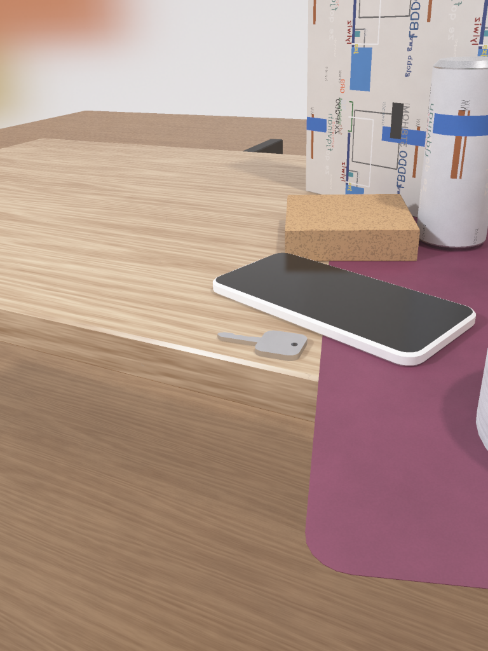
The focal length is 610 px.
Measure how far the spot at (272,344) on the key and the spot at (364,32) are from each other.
about 33.3 cm
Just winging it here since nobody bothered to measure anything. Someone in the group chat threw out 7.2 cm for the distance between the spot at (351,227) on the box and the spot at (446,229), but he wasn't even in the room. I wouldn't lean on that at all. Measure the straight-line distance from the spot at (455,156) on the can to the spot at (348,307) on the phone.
about 15.6 cm
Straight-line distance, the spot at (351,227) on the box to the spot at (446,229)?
about 7.5 cm
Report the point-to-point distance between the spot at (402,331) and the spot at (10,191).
about 51.3 cm
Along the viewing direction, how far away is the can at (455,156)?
about 43.1 cm
